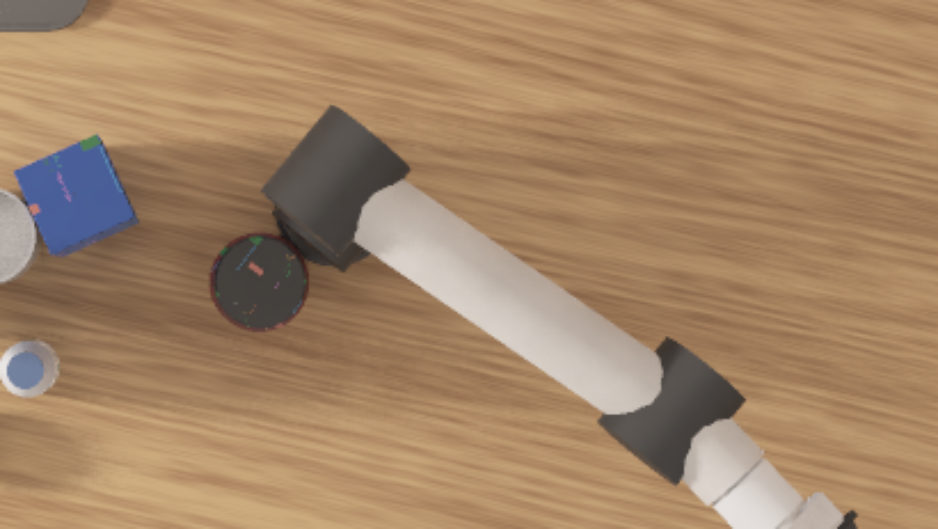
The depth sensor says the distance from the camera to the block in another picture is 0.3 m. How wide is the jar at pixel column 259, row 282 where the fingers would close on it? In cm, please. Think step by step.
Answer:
Depth ~ 229.1 cm
Edge pixels: (209, 282), (307, 282)
Size in pixels = 307 - 209 = 98 px
Focal length ~ 2850 px
True size = depth * size in pixels / focal length = 229.1 * 98 / 2850 = 7.9 cm
